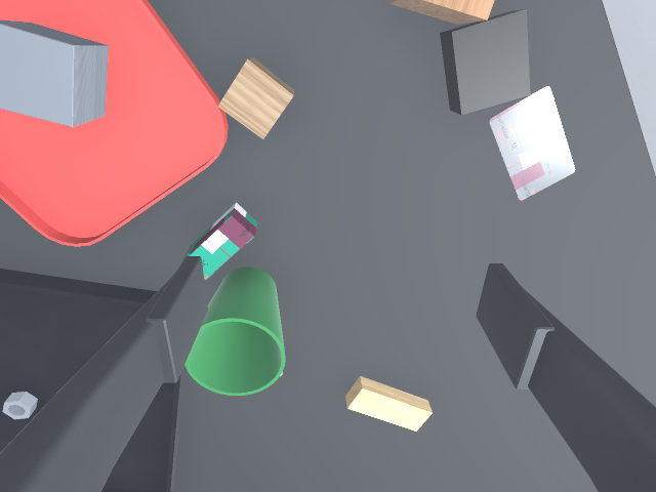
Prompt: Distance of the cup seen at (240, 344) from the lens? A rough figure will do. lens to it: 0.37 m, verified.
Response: 0.37 m

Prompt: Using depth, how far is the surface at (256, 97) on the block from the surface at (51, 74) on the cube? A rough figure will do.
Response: 0.13 m

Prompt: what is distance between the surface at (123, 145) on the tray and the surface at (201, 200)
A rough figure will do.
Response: 0.07 m

